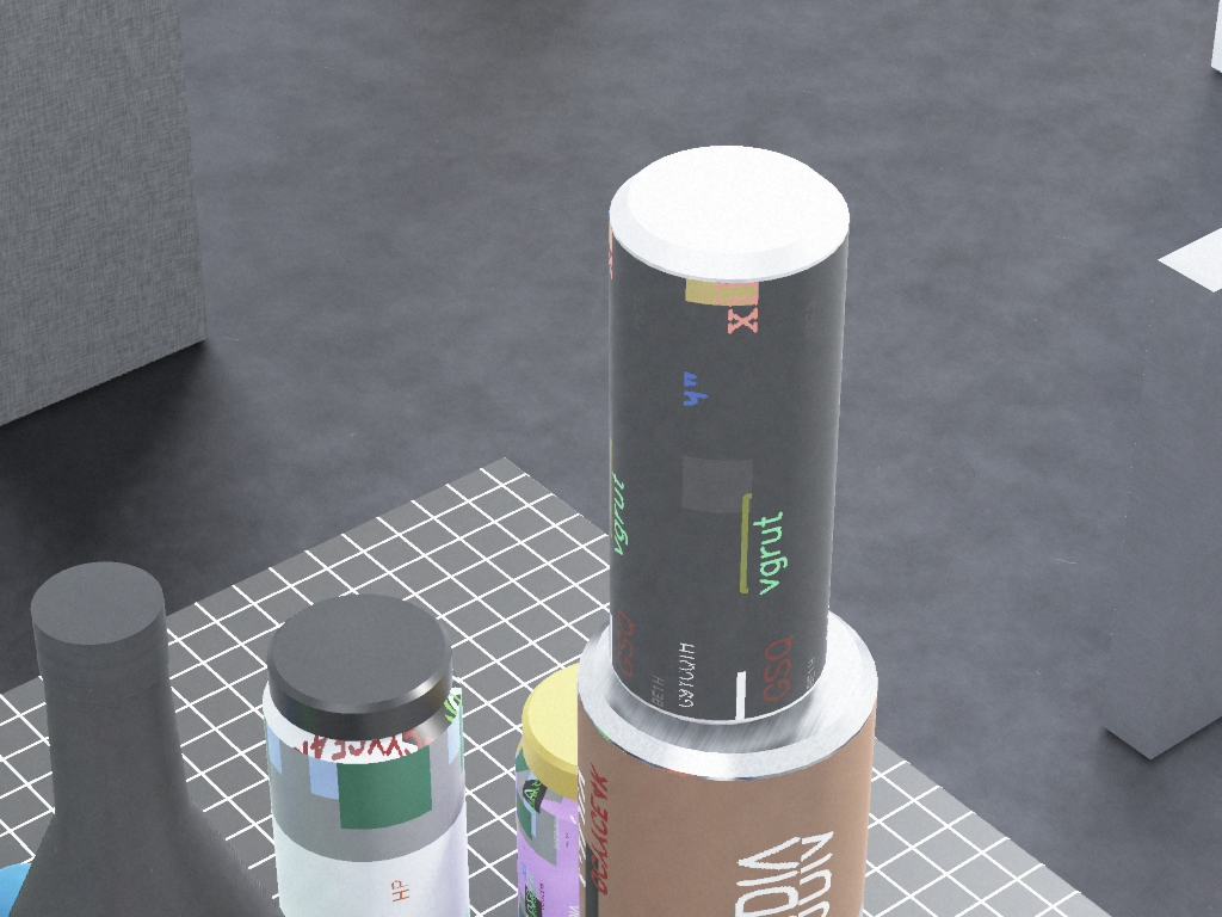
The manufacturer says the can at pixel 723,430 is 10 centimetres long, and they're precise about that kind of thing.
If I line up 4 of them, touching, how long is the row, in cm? 40
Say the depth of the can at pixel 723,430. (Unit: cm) 50.4
